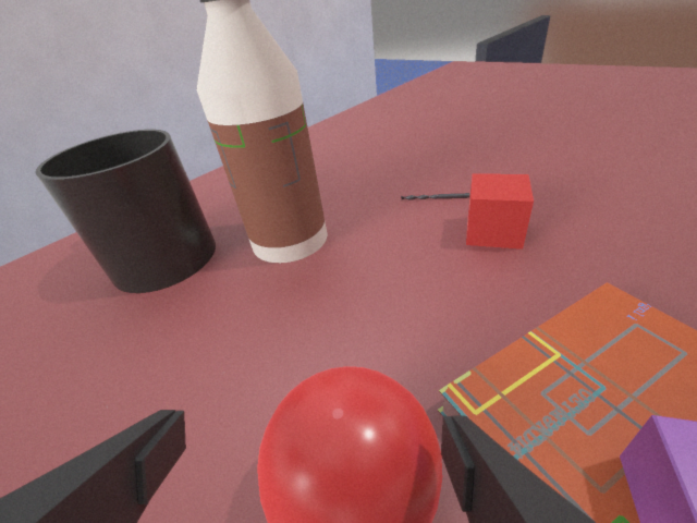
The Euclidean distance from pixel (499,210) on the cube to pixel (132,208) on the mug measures 25.1 centimetres.
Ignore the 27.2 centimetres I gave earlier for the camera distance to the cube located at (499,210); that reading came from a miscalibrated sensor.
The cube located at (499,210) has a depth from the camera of 25.5 centimetres.
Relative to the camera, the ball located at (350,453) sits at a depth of 10.6 centimetres.
